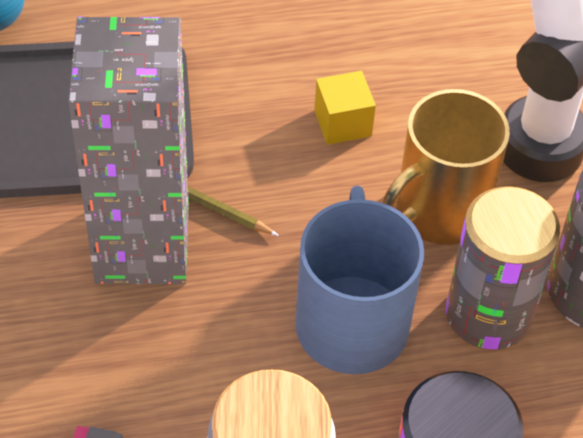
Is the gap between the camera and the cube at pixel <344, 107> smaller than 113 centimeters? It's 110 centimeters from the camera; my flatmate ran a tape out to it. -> yes
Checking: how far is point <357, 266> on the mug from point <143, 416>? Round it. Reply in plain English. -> Straight line: 19 centimeters.
